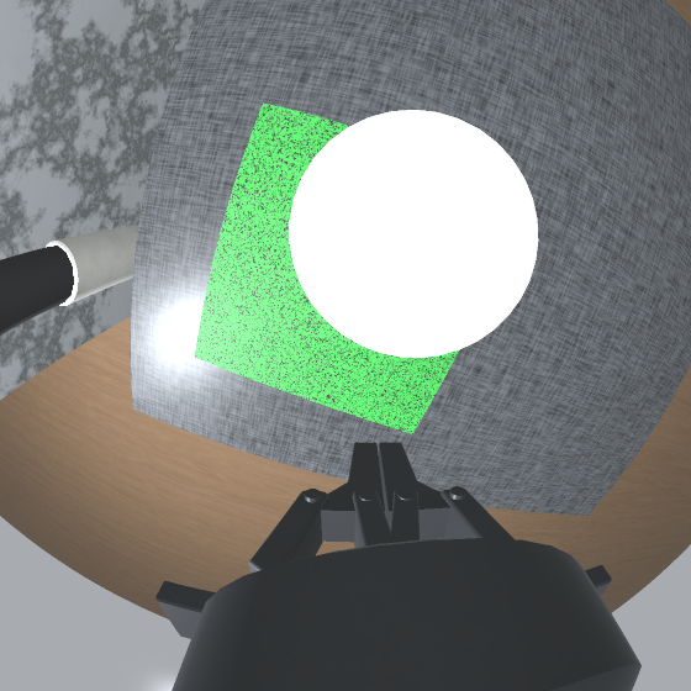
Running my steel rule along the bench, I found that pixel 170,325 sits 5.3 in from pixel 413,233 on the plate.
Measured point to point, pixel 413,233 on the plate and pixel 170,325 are 5.3 in apart.
